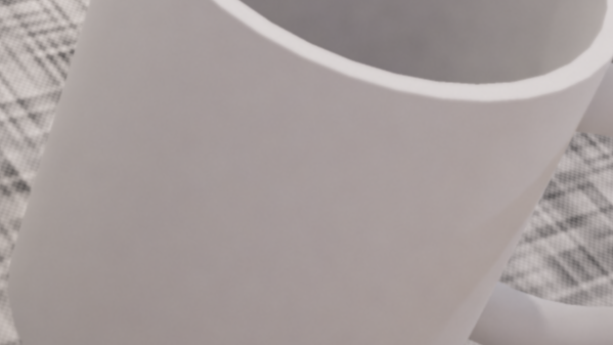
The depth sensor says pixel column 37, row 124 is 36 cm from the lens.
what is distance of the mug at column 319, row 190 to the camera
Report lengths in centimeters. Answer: It's 27.7 cm away.
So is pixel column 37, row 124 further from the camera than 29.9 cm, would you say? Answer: yes
